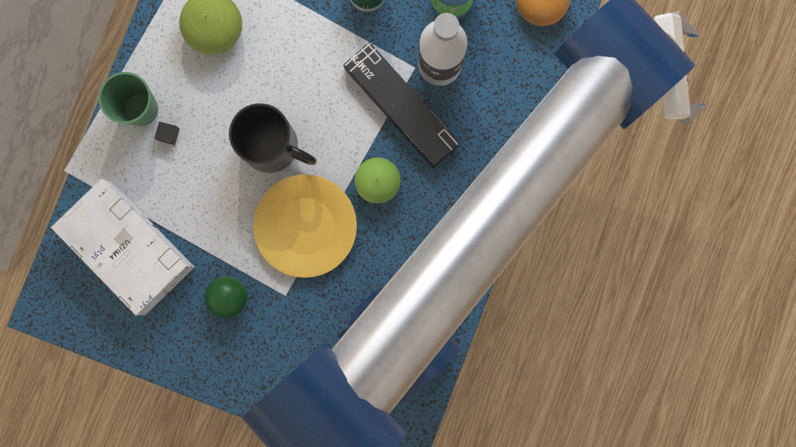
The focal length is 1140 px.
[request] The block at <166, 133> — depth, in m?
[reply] 1.54 metres.
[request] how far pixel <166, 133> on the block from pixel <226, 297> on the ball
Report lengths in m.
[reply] 0.24 metres.
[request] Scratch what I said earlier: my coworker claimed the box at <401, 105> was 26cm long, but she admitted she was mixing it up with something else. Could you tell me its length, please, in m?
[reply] 0.19 metres.
